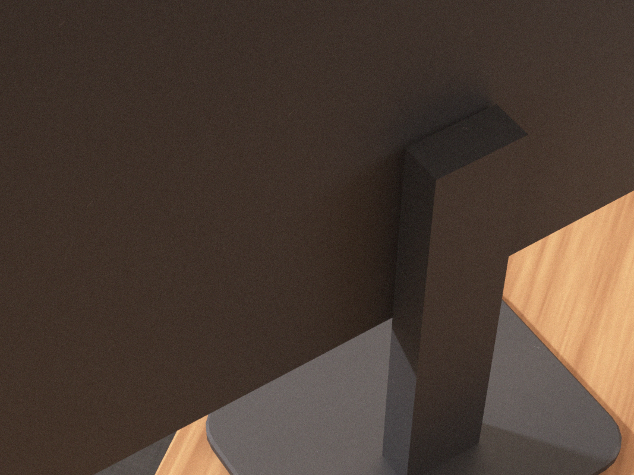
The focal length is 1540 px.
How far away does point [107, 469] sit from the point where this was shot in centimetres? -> 168.1
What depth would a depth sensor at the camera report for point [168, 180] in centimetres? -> 65.5
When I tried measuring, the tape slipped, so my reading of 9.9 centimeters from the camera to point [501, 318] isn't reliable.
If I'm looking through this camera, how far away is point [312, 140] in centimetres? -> 69.4
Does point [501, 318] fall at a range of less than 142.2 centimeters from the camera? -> Yes.
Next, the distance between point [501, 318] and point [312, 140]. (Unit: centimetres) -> 35.3
